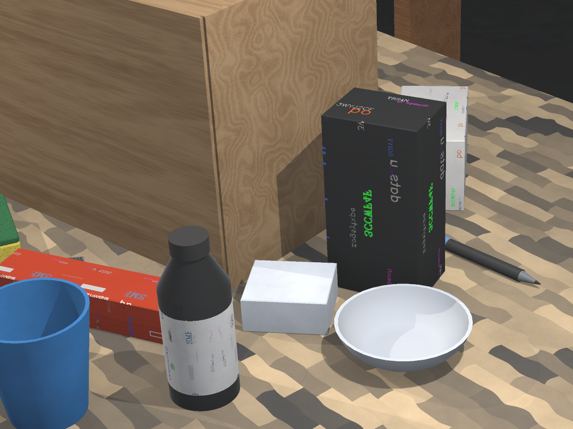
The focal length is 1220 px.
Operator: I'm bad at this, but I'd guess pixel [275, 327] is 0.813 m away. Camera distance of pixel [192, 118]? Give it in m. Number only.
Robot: 1.016
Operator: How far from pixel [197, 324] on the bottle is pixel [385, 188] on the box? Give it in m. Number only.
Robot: 0.209
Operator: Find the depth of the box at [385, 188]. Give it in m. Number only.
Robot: 1.006
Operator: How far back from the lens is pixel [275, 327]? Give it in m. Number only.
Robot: 1.02
